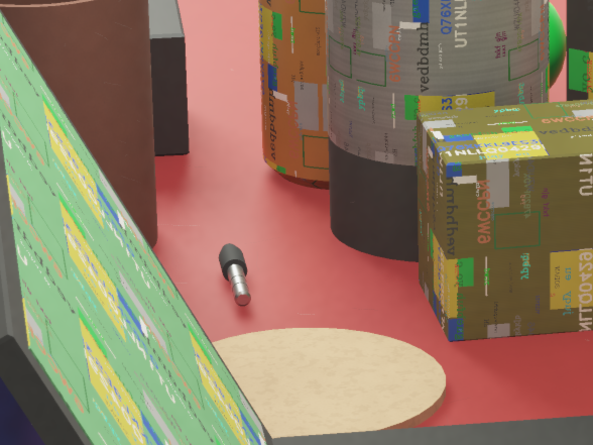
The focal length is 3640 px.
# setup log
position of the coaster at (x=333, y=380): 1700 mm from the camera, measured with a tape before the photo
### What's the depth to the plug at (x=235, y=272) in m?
1.82m

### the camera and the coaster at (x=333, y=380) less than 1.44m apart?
no

